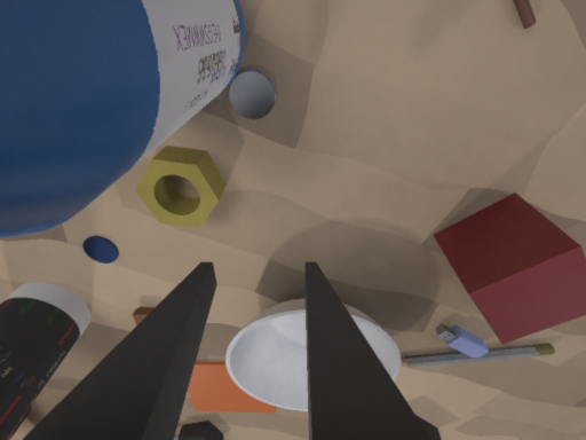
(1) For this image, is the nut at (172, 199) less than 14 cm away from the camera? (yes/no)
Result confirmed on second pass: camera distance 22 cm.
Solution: No.
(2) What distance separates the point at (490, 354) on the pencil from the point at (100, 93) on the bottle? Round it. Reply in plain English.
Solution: It comes to 39 cm.
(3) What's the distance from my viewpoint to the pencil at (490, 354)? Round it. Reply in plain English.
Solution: That's 31 cm.
